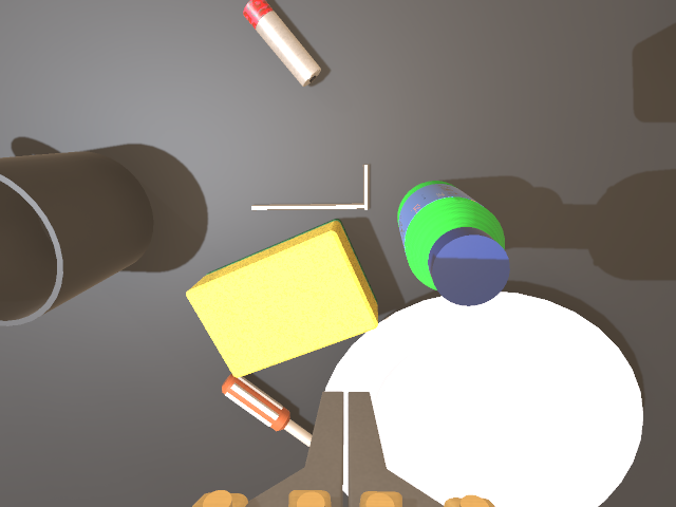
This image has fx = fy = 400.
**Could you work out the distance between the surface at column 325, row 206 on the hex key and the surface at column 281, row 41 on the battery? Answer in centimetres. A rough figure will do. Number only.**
10

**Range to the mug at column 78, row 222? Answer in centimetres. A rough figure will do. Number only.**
20

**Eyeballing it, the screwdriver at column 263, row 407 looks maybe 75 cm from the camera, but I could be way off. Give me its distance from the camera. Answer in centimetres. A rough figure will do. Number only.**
29

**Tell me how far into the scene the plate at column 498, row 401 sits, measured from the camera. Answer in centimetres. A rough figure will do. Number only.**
29

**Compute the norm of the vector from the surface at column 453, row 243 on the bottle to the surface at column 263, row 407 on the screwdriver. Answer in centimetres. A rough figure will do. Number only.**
21

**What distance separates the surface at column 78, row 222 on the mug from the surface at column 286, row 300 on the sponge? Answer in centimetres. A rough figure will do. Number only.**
12

